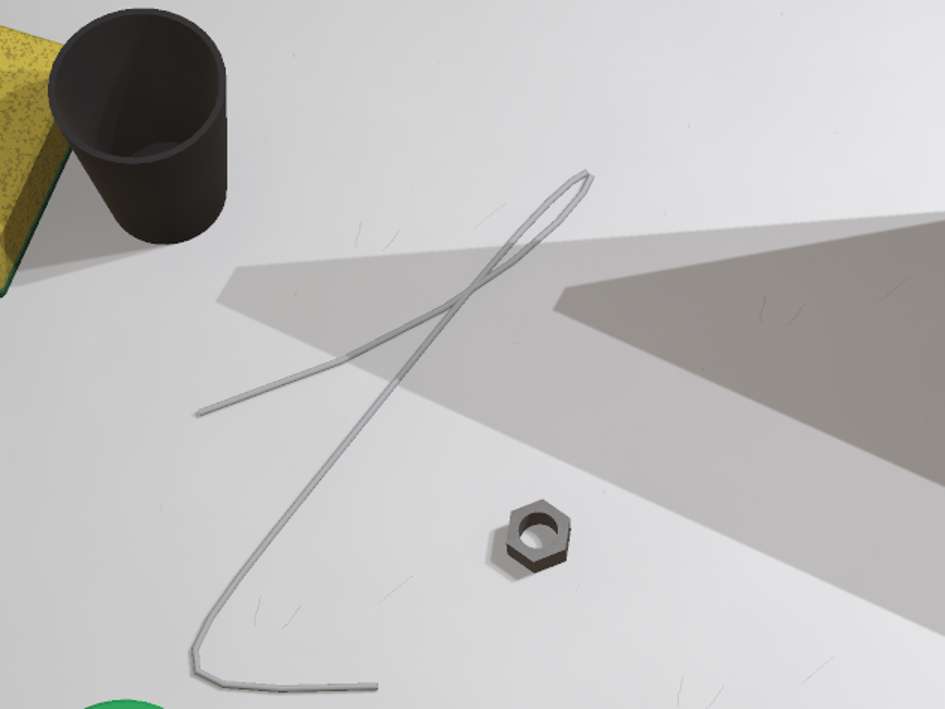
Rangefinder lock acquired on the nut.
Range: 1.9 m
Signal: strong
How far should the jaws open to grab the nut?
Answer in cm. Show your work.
Depth: about 190.0 cm, as given
Endpoints: (509, 532), (568, 541)
Size in the image = sqrt((568 - 509)^2 + (541 - 532)^2) = 60 px
Focal length: about 3530 px
Physical size = depth * size in the image / focal length = 190.0 * 60 / 3530 = 3.2 cm
